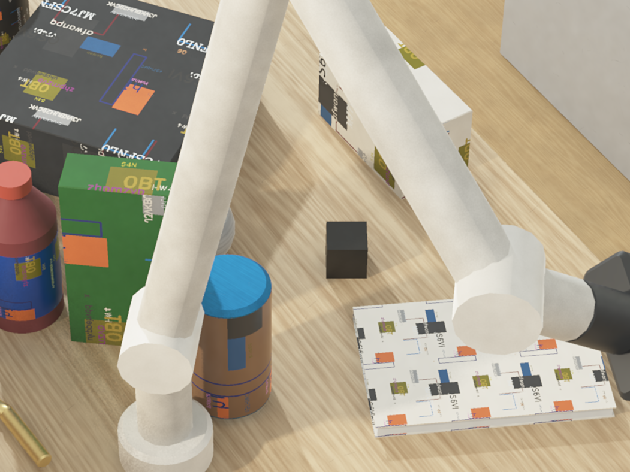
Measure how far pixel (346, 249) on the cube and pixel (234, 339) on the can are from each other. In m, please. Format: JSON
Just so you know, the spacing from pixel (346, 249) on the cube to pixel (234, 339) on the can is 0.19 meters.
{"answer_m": 0.19}
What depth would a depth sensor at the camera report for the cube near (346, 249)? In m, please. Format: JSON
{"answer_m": 1.91}
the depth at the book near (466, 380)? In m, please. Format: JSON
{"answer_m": 1.84}
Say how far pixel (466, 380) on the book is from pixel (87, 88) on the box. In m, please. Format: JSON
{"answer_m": 0.42}
